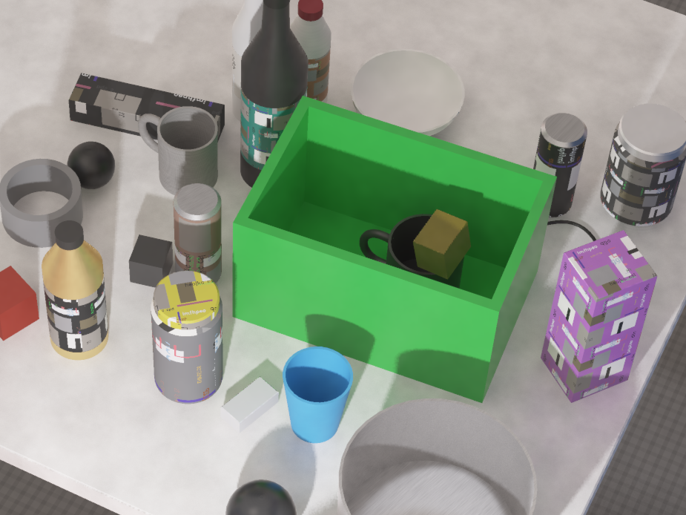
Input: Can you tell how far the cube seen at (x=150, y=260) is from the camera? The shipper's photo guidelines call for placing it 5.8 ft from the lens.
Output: The depth is 7.4 ft.
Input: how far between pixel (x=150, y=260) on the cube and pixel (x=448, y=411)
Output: About 1.3 ft.
